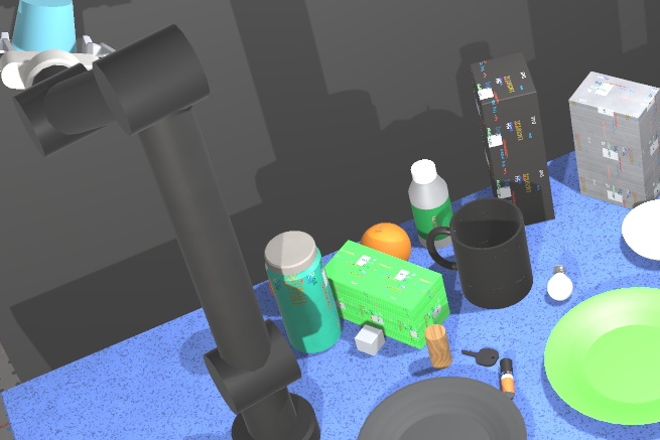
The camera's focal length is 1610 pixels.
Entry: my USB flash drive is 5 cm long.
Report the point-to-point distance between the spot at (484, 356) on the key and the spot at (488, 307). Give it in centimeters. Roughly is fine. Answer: around 8 cm
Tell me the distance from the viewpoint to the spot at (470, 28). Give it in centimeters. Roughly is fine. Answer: around 236 cm
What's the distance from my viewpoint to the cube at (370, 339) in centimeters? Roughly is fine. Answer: around 189 cm
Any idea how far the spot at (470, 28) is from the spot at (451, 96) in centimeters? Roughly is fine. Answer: around 12 cm
